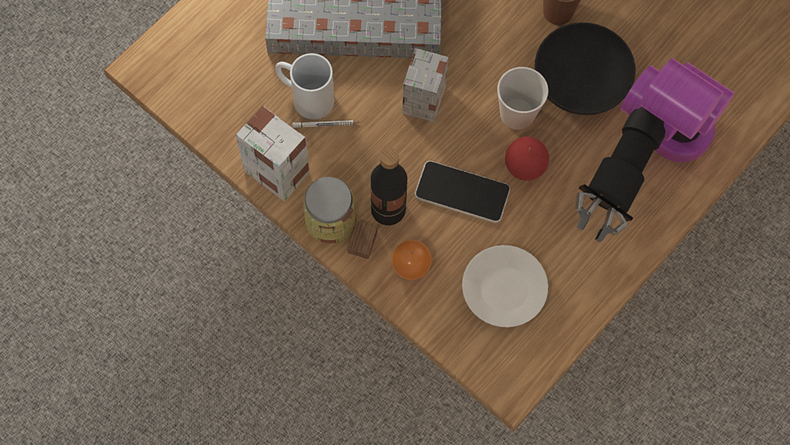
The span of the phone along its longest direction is 0.15m.
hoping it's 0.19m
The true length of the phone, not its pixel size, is 0.15m.
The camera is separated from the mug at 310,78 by 2.48m.
